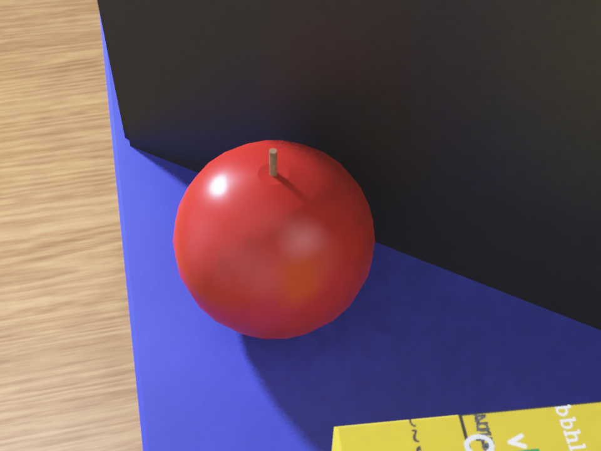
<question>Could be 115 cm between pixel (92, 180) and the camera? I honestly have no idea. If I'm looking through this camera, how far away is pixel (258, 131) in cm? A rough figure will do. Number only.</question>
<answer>32</answer>
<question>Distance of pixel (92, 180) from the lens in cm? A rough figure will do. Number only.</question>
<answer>137</answer>
